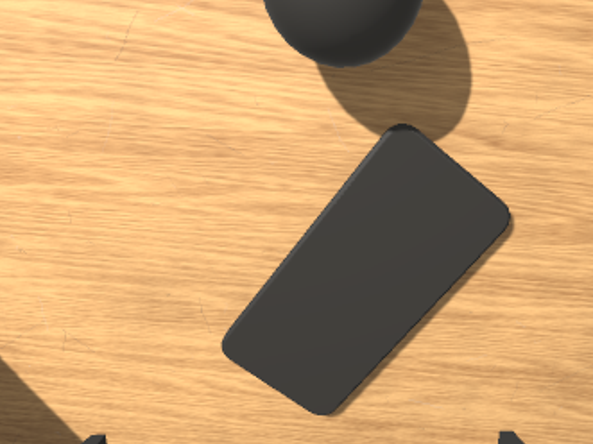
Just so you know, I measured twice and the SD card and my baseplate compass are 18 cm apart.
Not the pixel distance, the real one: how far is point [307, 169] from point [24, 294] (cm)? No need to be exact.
16 cm
